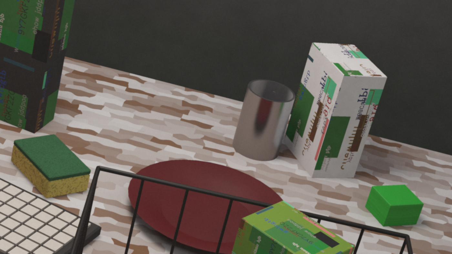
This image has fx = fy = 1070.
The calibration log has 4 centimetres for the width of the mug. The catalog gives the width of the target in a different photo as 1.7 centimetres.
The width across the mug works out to 4 centimetres.
